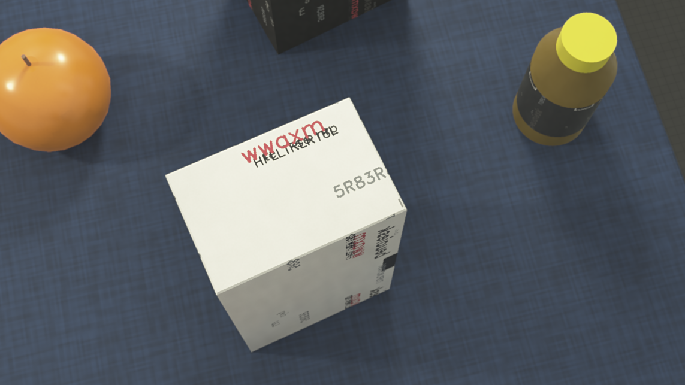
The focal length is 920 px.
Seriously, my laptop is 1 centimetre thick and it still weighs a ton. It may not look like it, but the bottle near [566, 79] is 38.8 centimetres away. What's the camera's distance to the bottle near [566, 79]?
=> 38.8 centimetres
